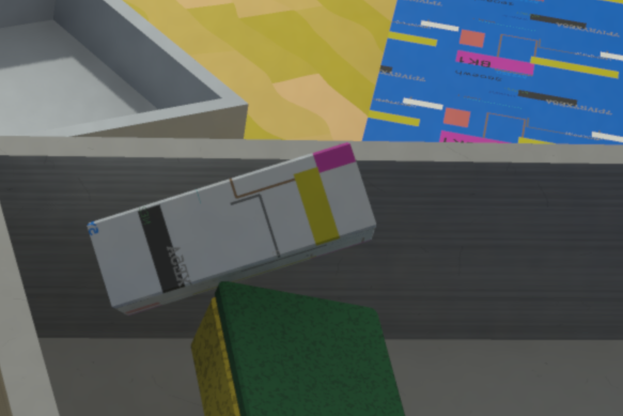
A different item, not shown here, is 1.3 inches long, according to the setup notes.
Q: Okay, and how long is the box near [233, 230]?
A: 3.4 inches
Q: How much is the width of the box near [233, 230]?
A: 1.2 inches
